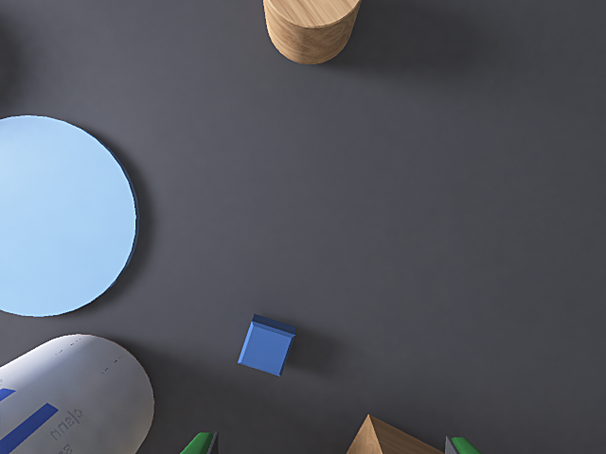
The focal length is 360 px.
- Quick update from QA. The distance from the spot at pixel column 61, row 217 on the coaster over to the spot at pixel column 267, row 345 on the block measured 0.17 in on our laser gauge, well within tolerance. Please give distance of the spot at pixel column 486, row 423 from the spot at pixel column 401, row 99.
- About 6.4 in apart.
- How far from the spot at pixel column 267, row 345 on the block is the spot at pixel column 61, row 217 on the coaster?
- Roughly 4.3 in. The 0.17 in figure must have the wrong number or unit.
